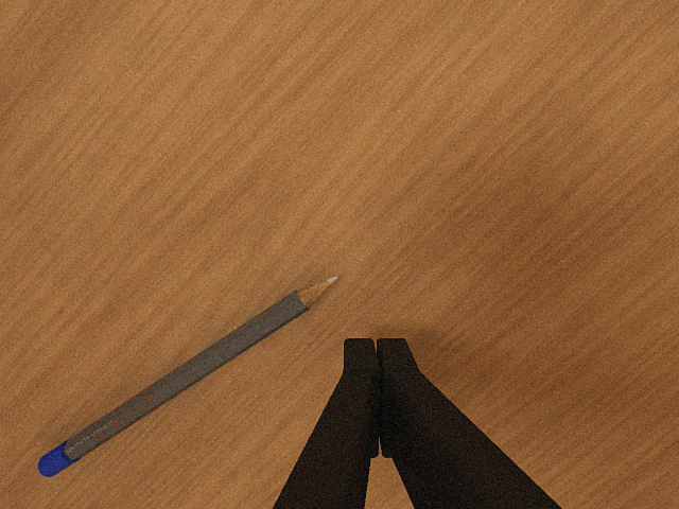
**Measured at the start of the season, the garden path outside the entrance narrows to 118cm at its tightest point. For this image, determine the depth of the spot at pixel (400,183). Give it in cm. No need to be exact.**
Somewhere near 10cm.

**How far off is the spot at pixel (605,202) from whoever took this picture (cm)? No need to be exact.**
The depth is 11cm.

